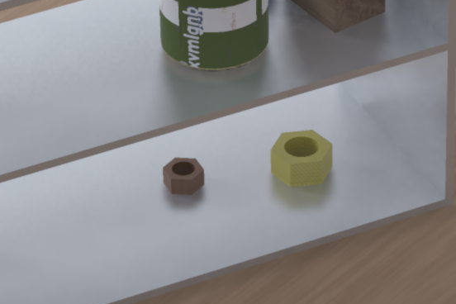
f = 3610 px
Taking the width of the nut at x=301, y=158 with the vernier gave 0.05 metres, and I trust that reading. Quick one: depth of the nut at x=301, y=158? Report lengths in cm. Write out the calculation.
True size ≈ 5.0 cm, as given
Edges: (271, 160), (332, 156)
Size in the image = √((332 − 271)² + (160 − 156)²) = 61 px
Distance from the camera = focal length × true size ÷ size in the image = 3610 × 5.0 ÷ 61 = 295.9 cm
